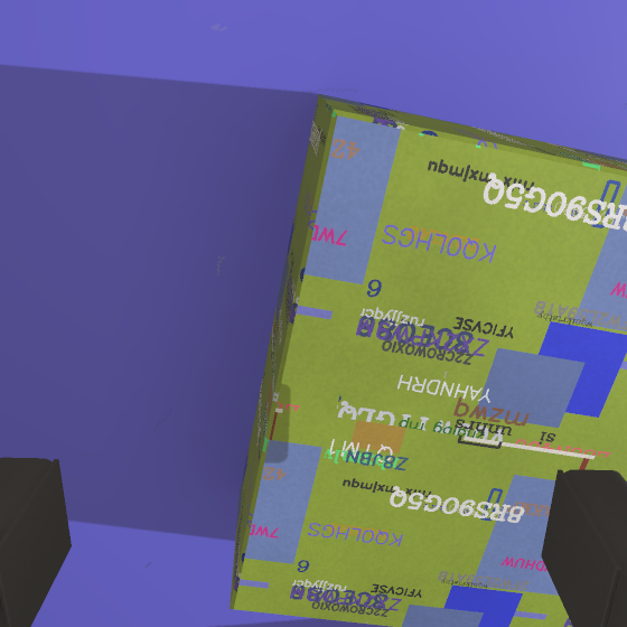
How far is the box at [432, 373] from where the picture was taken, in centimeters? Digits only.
11.7

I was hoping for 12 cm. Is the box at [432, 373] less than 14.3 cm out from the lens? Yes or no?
yes

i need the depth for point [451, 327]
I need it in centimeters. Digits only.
11.4

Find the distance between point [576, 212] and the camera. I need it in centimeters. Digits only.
10.7

